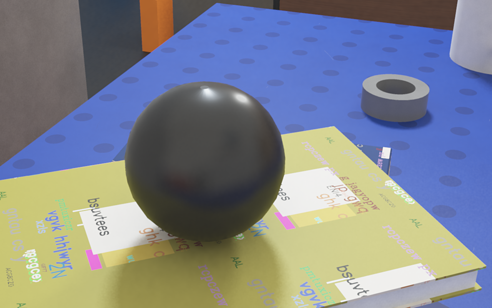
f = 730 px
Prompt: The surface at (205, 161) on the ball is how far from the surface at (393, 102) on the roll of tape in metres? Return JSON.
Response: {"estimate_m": 0.371}

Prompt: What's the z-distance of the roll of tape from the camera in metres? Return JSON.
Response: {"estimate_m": 0.578}

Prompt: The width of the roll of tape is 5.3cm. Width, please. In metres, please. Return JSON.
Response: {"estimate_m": 0.053}

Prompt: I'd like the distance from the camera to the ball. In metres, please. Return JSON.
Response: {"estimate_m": 0.234}

